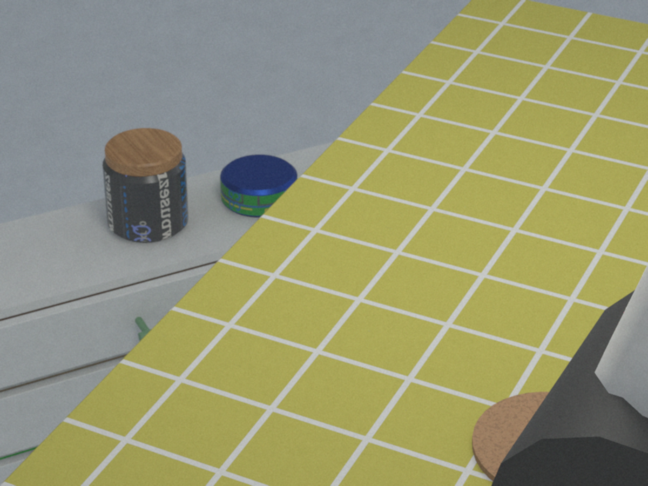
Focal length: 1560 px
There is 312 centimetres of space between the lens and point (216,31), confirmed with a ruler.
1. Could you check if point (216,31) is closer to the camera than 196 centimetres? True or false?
False
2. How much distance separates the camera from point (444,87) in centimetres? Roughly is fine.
Roughly 119 centimetres
